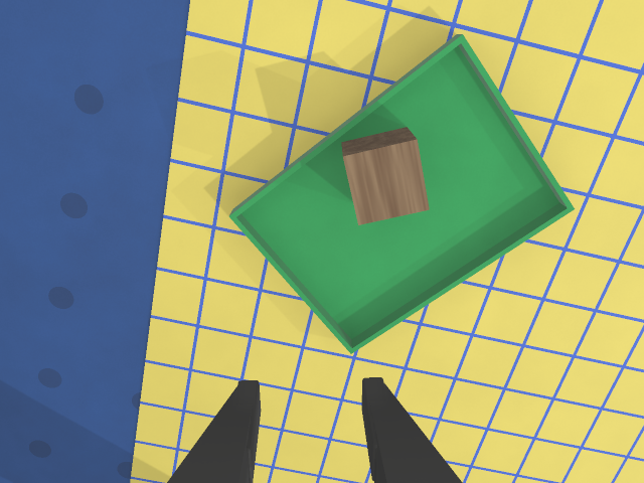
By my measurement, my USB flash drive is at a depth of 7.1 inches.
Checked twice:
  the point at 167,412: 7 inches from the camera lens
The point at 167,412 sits 7 inches from the camera.
